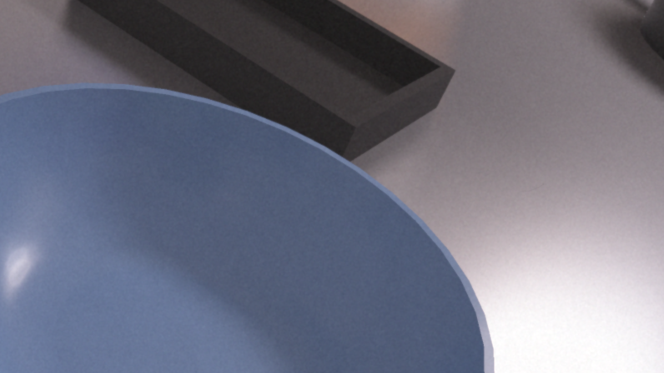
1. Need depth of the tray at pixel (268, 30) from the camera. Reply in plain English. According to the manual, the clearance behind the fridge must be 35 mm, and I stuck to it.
The tray at pixel (268, 30) has a depth from the camera of 471 mm.
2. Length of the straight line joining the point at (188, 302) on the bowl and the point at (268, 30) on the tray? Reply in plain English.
A straight line from the point at (188, 302) on the bowl to the point at (268, 30) on the tray would be 216 mm long.
